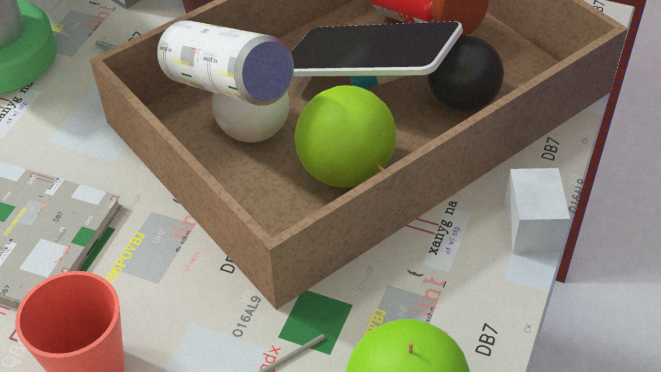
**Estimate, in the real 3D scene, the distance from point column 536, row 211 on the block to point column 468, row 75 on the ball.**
14.4 cm.

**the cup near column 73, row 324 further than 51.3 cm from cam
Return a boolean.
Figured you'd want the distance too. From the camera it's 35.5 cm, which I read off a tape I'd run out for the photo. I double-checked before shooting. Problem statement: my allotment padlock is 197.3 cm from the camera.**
False.

